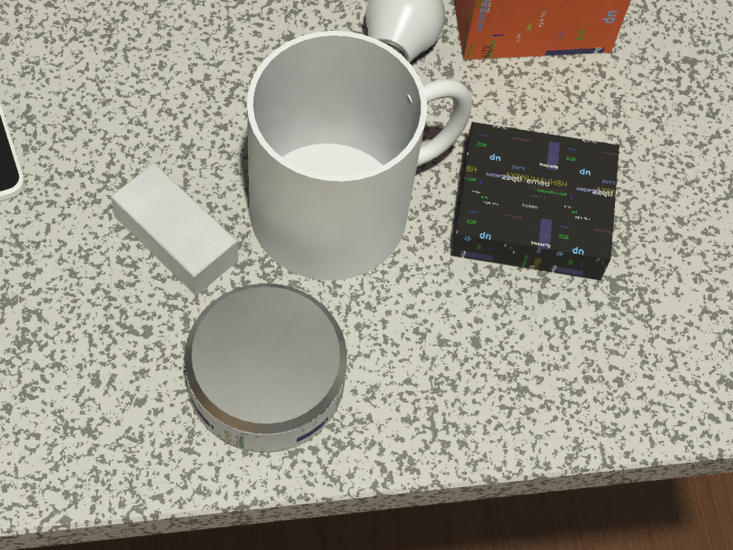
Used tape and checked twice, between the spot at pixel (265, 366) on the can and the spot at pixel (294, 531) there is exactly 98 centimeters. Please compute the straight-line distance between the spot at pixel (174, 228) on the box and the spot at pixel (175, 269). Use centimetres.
The segment joining the spot at pixel (174, 228) on the box and the spot at pixel (175, 269) has a length of 2.5 centimeters.
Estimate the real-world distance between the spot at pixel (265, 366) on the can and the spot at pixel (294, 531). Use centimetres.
A straight line from the spot at pixel (265, 366) on the can to the spot at pixel (294, 531) would be 98 centimeters long.
